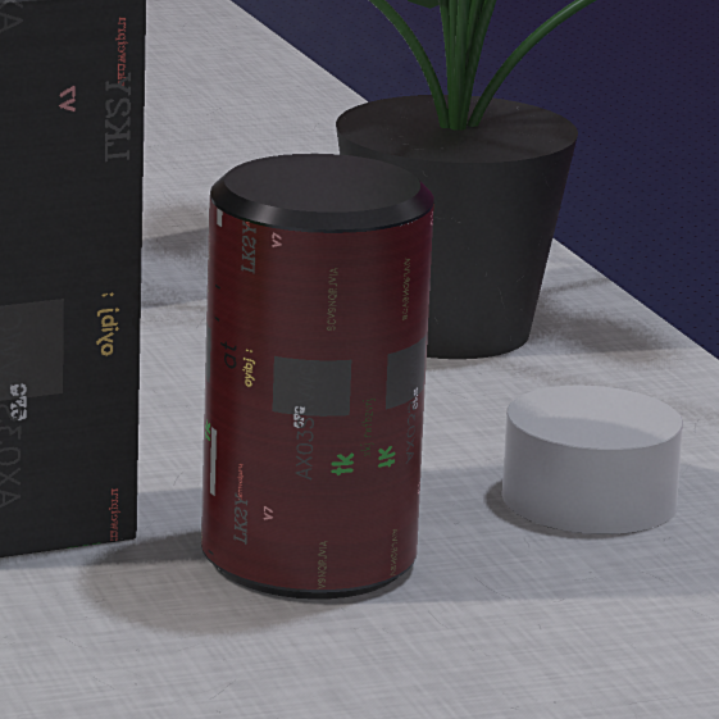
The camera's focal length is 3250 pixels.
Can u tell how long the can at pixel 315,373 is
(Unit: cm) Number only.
13.3
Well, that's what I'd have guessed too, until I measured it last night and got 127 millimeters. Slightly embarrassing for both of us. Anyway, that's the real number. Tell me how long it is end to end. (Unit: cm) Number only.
12.7
